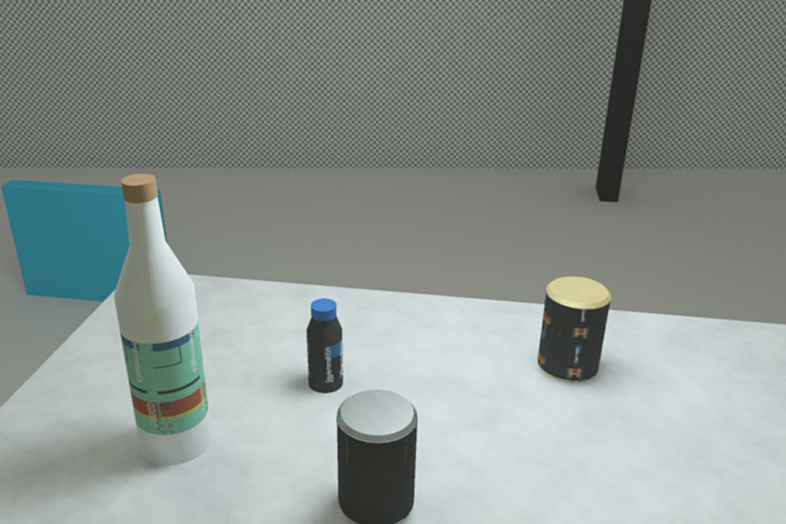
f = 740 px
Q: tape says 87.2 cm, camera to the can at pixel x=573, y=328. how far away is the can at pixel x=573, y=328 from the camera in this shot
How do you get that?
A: Distance: about 87.2 cm (as stated)
No estimate is needed, so the answer is 87.2 cm.
